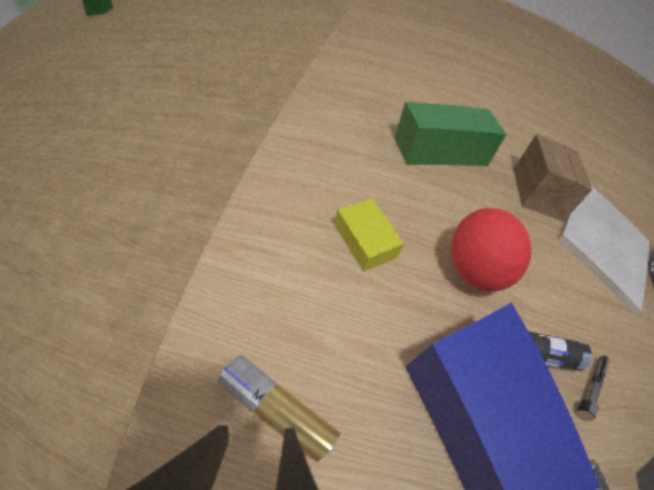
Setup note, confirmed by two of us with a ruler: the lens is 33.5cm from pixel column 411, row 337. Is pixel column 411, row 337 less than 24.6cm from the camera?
No.

